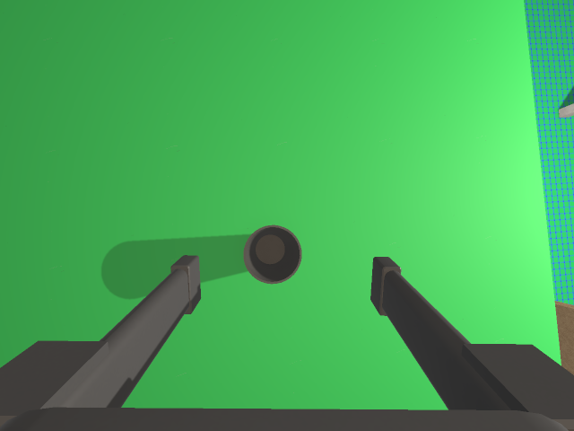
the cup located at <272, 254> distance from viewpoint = 48.8 centimeters
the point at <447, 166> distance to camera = 53.1 centimeters
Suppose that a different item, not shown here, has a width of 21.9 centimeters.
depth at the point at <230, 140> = 49.5 centimeters
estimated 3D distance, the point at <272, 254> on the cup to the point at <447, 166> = 36.6 centimeters
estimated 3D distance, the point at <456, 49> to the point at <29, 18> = 76.4 centimeters
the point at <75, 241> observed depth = 46.3 centimeters
